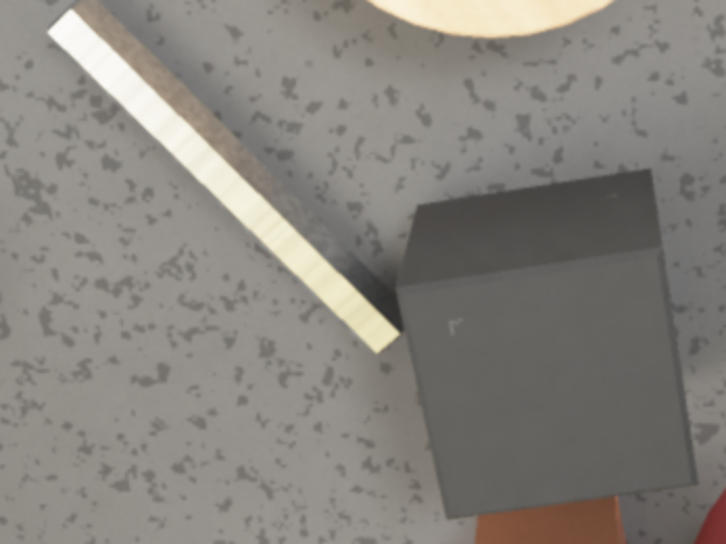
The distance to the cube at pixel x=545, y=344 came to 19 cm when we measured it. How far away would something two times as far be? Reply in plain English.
That comes to 38 cm.
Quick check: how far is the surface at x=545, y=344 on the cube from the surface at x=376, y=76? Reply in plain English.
It comes to 4.5 cm.
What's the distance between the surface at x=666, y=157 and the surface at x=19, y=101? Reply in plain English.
It comes to 8.4 cm.
